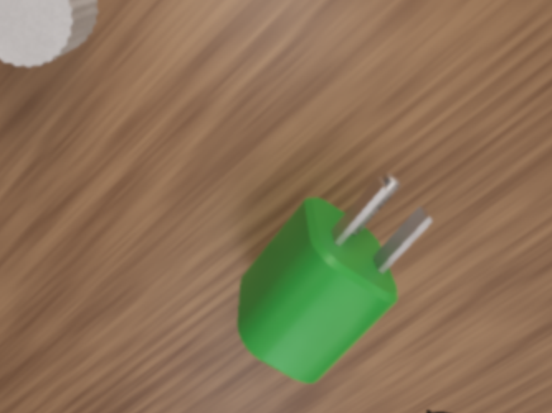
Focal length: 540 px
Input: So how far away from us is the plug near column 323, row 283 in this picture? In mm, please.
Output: 116mm
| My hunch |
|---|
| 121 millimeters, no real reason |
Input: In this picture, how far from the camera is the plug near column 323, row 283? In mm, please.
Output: 116mm
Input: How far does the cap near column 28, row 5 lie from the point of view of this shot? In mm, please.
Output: 105mm
